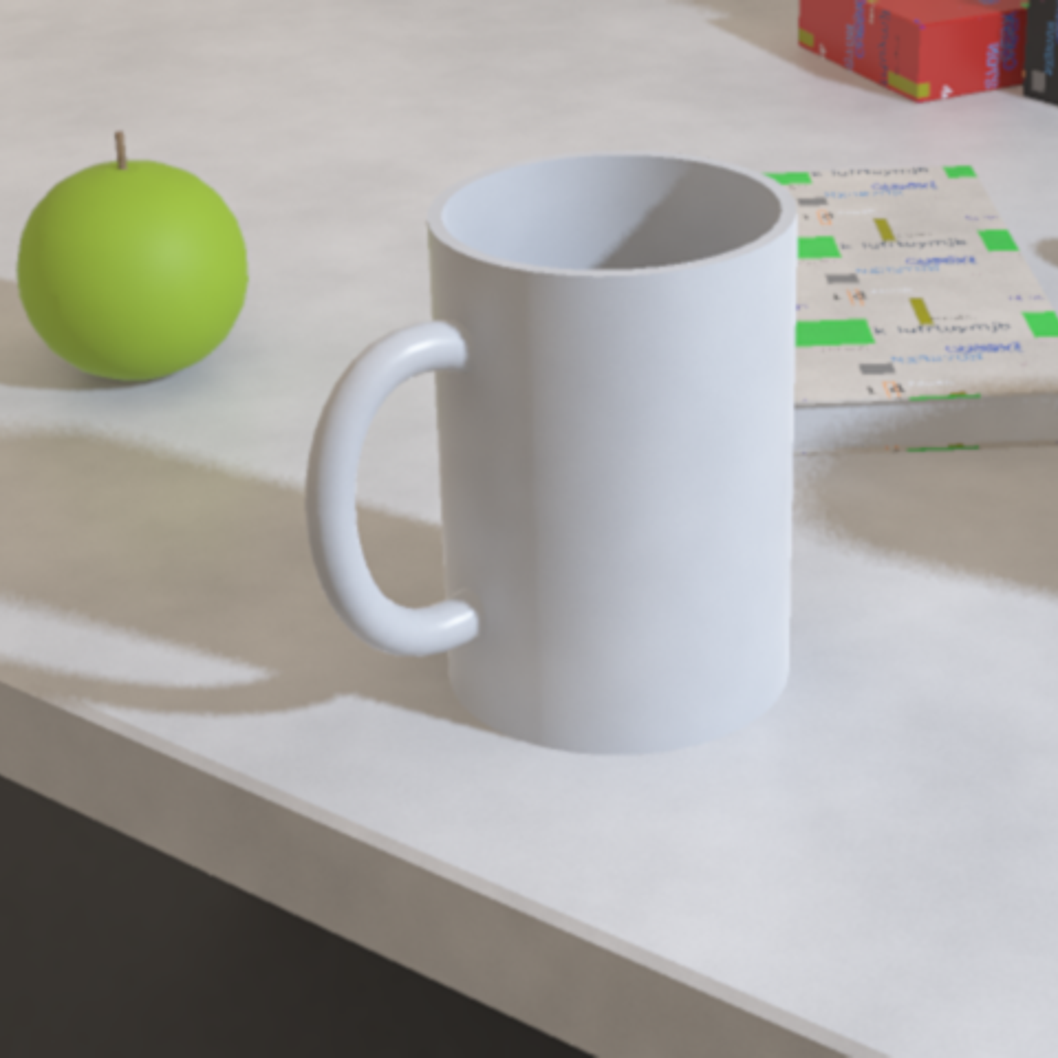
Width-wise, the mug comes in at 10 cm.
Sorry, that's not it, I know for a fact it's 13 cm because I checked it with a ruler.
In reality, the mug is 13 cm wide.
